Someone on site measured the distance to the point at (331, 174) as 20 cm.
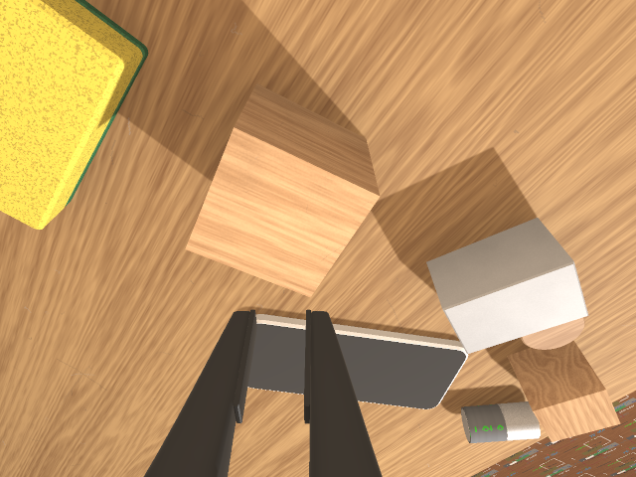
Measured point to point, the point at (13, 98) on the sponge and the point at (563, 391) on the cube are 45 cm apart.
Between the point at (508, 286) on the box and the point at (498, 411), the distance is 22 cm.
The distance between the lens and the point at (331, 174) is 20 cm.
